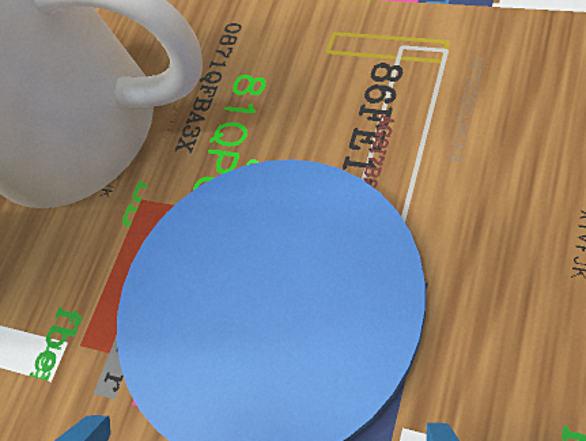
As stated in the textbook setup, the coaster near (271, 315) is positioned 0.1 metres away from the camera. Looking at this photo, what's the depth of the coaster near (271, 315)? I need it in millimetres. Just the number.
100

